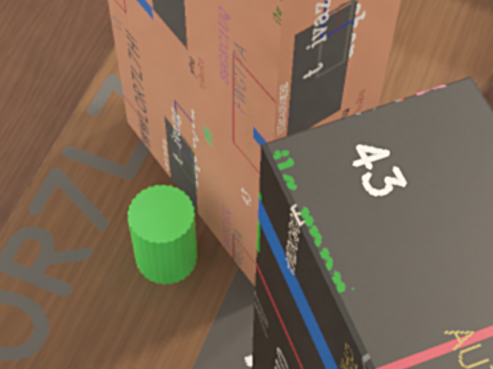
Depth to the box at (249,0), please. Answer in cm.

Approximately 22.6 cm

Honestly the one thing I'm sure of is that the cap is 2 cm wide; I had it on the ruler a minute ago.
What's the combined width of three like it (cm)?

6 cm

